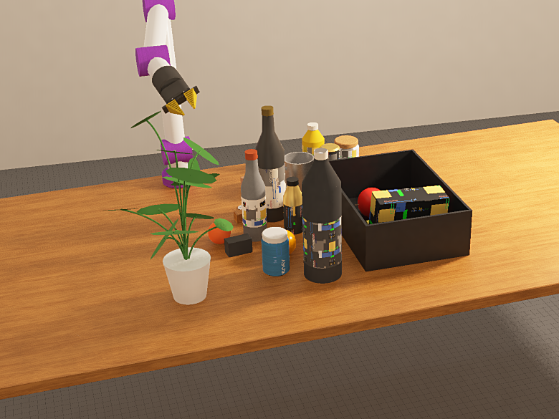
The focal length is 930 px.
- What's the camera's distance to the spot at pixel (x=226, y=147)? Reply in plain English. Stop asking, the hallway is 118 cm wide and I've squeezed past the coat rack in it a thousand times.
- In camera coordinates, the spot at pixel (x=226, y=147) has a depth of 481 cm.
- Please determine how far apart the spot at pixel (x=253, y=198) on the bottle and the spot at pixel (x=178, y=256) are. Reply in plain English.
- Measured in 3D, the distance from the spot at pixel (x=253, y=198) on the bottle to the spot at pixel (x=178, y=256) is 28 cm.
